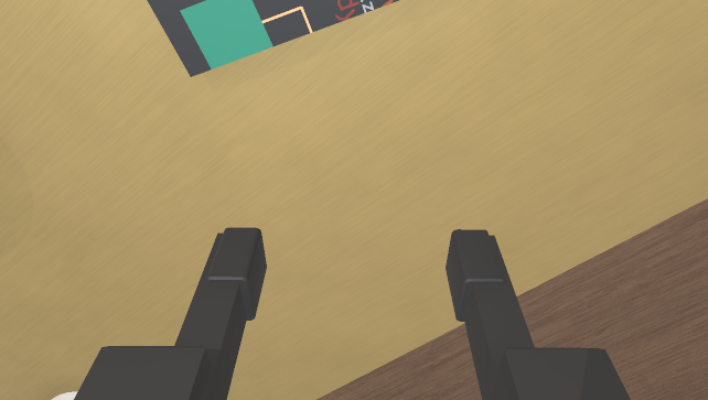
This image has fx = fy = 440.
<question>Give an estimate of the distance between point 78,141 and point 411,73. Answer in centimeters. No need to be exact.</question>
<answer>Straight line: 25 centimeters.</answer>
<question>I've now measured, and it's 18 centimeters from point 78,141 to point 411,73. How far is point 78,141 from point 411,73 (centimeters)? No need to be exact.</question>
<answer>I get 18 centimeters.</answer>
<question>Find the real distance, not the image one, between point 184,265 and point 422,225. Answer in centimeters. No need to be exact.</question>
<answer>I get 15 centimeters.</answer>
